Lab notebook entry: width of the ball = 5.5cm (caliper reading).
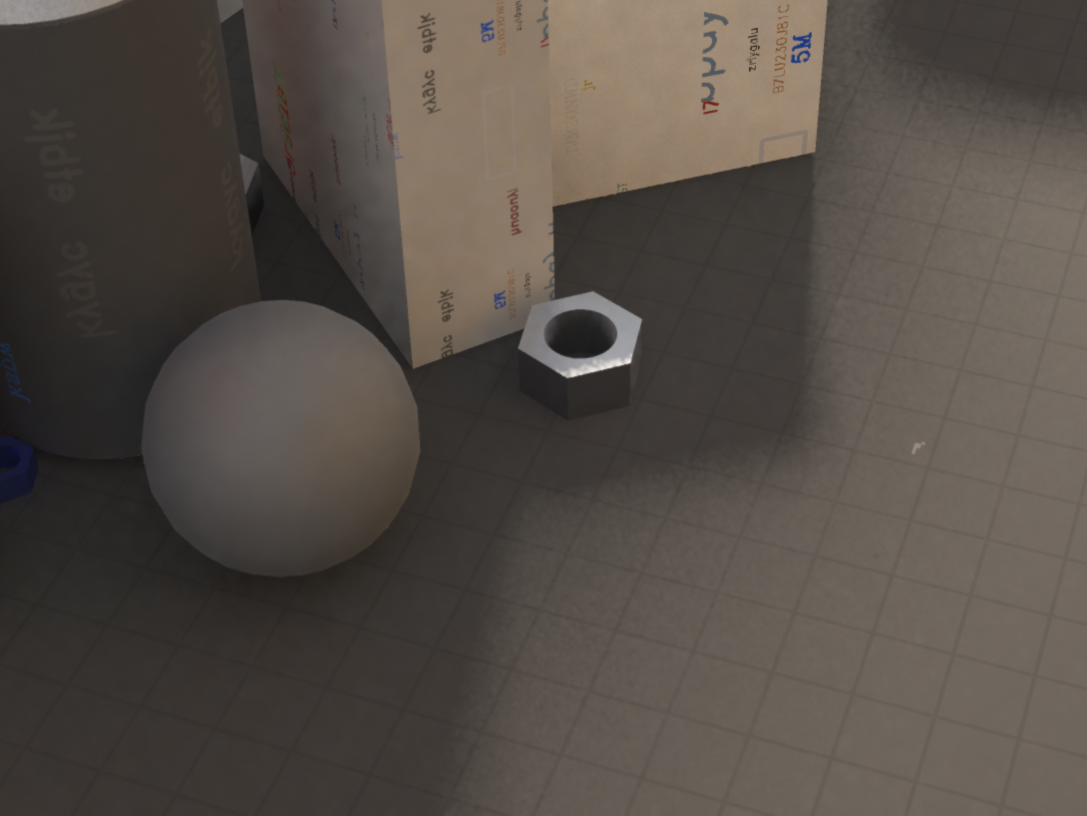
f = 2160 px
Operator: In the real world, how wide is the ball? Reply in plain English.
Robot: Based on your figure, 5.5cm.
